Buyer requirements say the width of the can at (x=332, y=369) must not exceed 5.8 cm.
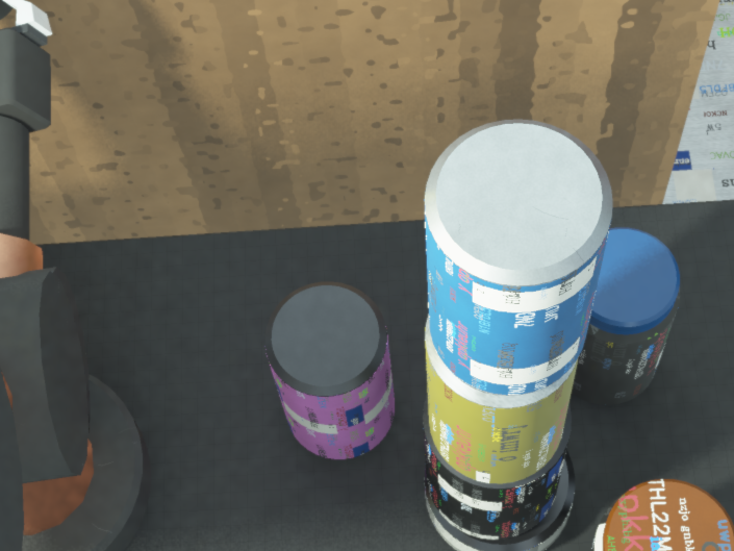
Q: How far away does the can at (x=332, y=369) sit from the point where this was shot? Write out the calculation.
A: Actual size: about 6.2 cm
Endpoints: (274, 379), (389, 362)
Size in the image = sqrt((389 - 274)^2 + (379 - 362)^2) = 116 px
Focal length: about 1490 px
Depth = focal length * actual size / size in the image = 1490 * 6.2 / 116 = 79.6 cm
